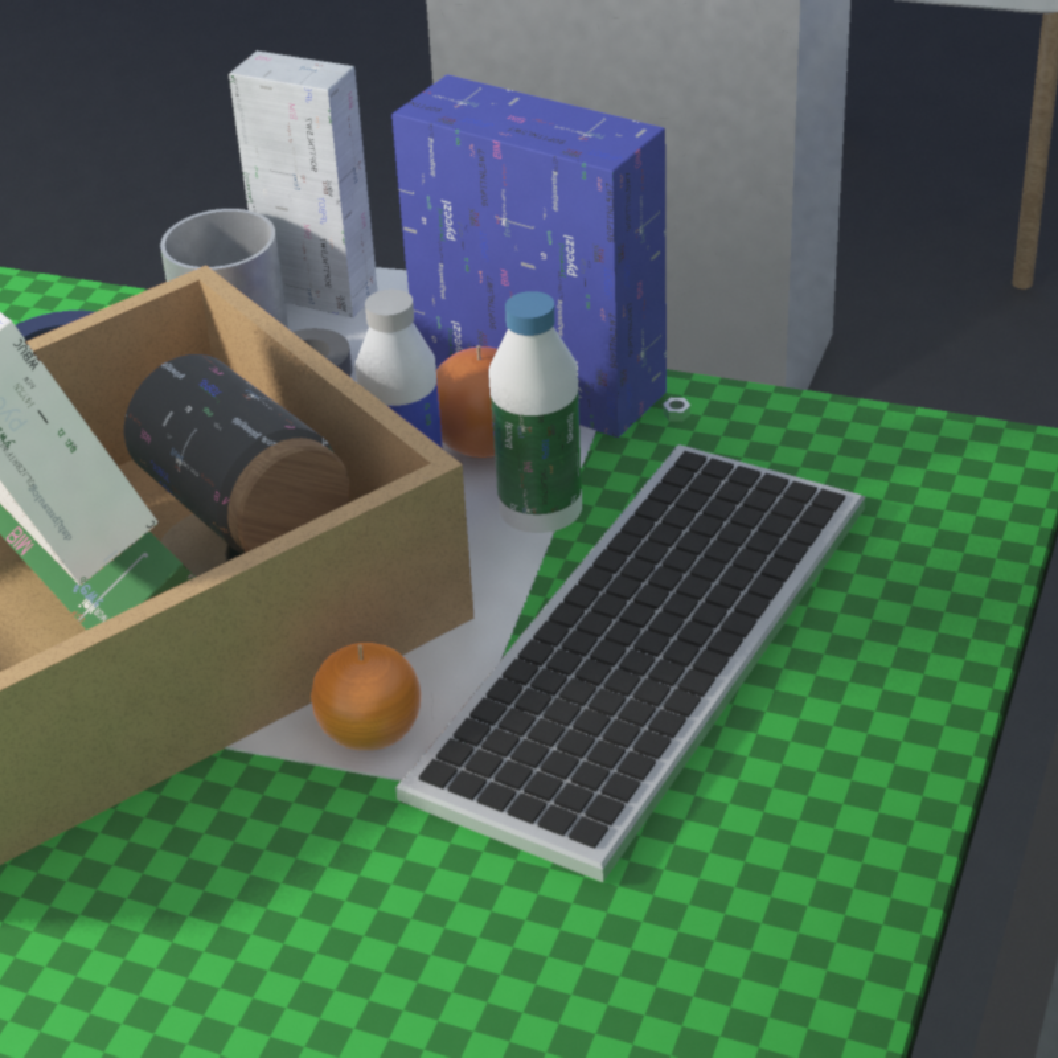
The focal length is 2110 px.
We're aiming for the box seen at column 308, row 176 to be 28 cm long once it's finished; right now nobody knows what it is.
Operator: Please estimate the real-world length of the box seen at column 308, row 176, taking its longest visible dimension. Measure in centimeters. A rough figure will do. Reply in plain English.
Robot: The true length of the box seen at column 308, row 176, not its pixel size, is 20 cm.
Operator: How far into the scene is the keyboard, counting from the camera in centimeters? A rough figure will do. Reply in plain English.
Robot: The keyboard sits 124 cm from the camera.
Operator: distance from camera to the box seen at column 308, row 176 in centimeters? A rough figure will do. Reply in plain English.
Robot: The box seen at column 308, row 176 sits 153 cm from the camera.
